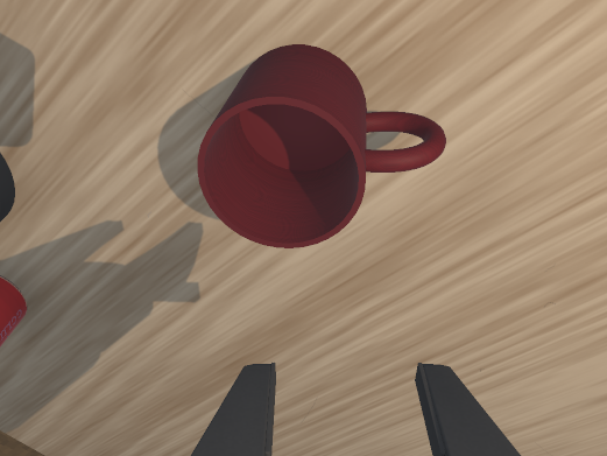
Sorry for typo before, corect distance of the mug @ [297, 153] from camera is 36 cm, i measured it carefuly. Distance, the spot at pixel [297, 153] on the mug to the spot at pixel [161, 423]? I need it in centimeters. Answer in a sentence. I get 38.7 cm.
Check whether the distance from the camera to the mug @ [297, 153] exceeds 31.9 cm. Yes.
